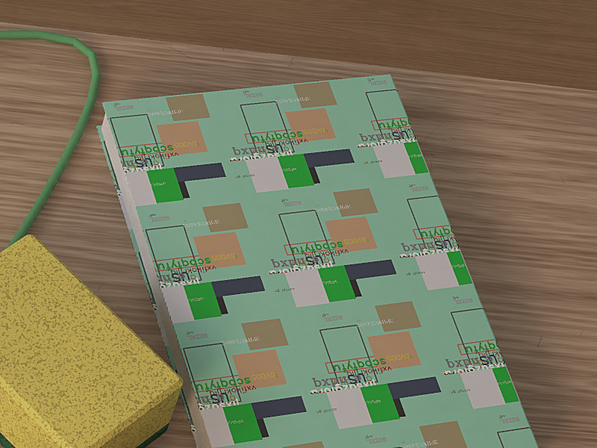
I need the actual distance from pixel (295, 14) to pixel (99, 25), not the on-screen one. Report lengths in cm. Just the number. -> 18.5
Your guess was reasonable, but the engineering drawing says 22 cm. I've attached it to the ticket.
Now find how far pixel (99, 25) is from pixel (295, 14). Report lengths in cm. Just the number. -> 22
